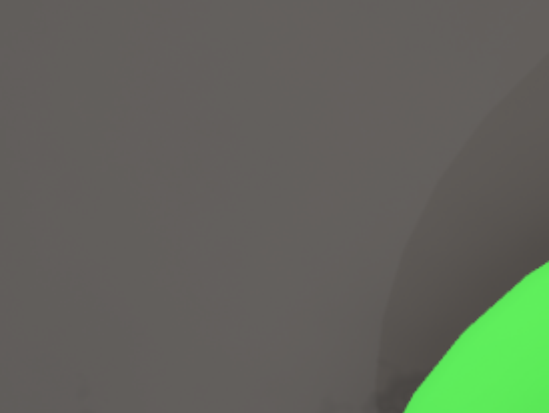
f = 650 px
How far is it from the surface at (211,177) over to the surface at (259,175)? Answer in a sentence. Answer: Measured point to point, the surface at (211,177) and the surface at (259,175) are 0.01 m apart.
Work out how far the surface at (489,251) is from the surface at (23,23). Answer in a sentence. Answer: The direct distance between the surface at (489,251) and the surface at (23,23) works out to 0.102 m.
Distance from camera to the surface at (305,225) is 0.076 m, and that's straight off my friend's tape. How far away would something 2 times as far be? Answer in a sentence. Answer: It works out to 0.152 m.
